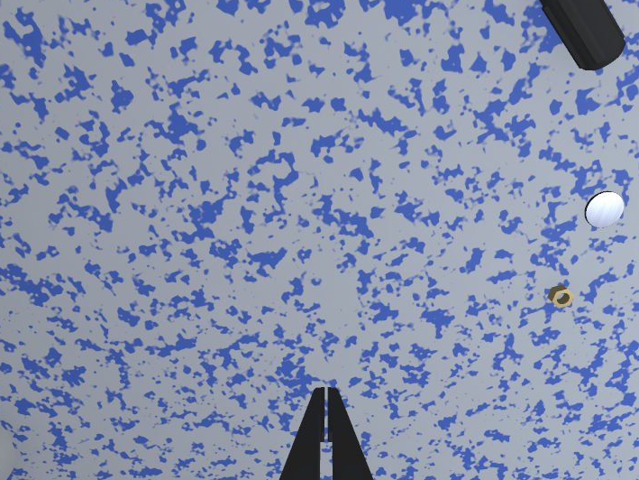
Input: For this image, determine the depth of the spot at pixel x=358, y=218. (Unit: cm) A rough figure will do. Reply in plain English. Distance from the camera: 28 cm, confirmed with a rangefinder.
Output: The depth at the spot at pixel x=358, y=218 is 28 cm.
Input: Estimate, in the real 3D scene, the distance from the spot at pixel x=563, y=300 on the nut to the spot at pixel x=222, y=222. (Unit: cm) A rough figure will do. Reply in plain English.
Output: In the real scene, the spot at pixel x=563, y=300 on the nut and the spot at pixel x=222, y=222 are separated by 23 cm, point to point.
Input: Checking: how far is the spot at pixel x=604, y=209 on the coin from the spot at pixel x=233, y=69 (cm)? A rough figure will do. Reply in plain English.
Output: The segment joining the spot at pixel x=604, y=209 on the coin and the spot at pixel x=233, y=69 has a length of 24 cm.
